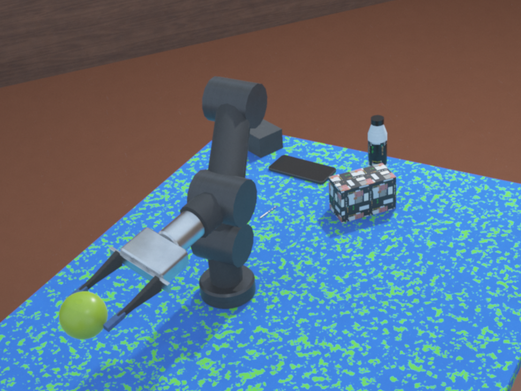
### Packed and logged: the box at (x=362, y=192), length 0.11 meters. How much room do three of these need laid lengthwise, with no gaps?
0.33 meters

